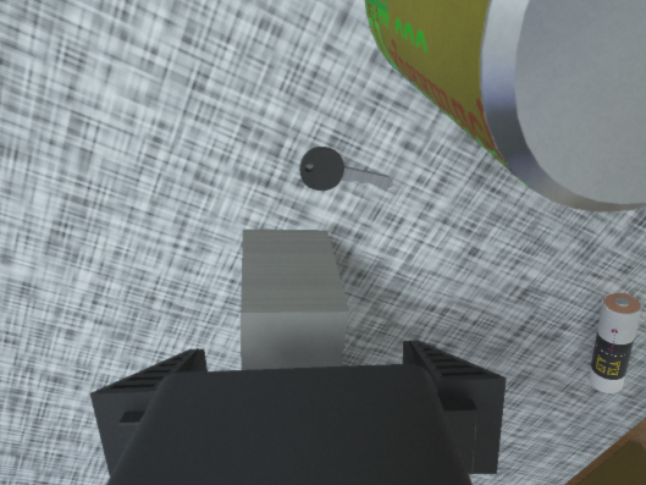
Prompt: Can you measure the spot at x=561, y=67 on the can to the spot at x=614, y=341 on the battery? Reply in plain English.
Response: Around 235 millimetres.

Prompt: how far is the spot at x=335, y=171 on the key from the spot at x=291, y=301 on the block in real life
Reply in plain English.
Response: My estimate is 61 millimetres.

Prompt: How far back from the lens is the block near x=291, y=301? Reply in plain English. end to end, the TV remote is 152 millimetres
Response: About 175 millimetres.

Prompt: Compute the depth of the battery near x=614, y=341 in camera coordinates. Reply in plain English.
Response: It's roughly 264 millimetres from the lens.

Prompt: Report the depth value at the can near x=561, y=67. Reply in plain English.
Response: It's 82 millimetres away.

